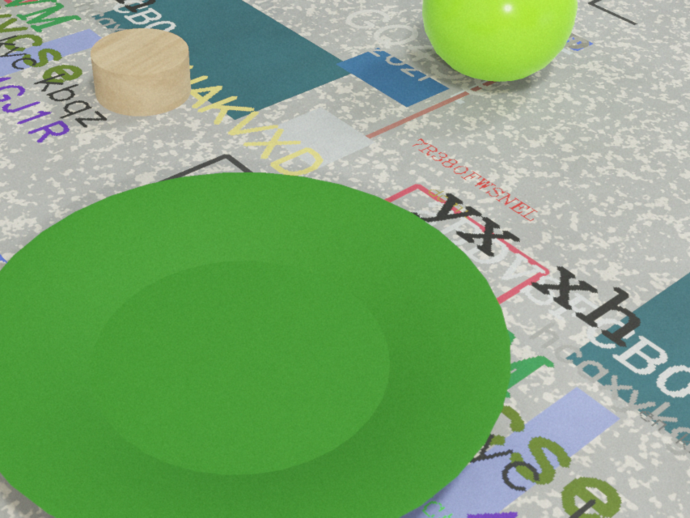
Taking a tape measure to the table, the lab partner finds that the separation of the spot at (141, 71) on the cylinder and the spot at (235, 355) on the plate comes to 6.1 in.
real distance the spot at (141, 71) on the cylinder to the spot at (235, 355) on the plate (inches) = 6.1
